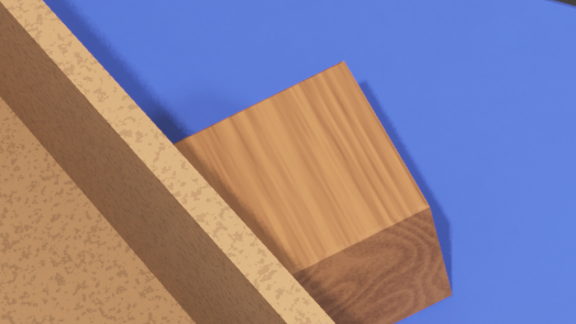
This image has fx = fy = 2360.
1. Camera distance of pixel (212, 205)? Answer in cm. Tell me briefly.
54 centimeters, roughly.
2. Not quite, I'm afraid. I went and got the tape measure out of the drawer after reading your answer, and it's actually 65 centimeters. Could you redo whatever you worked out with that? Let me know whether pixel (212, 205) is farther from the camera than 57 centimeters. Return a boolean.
true
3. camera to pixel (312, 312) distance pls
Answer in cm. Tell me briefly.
63 centimeters.
